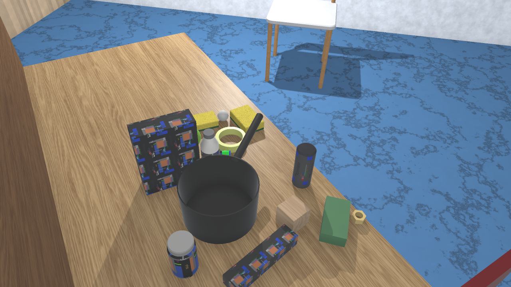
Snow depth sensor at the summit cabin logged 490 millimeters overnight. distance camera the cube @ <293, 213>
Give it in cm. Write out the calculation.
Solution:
Actual span ≈ 8.3 cm
Opposite edges: (281, 203), (304, 225)
Span in the image = sqrt((304 - 281)^2 + (225 - 203)^2) = 32 px
Focal length ≈ 360 px
Depth = focal length * actual span / span in the image = 360 * 8.3 / 32 = 93.4 cm
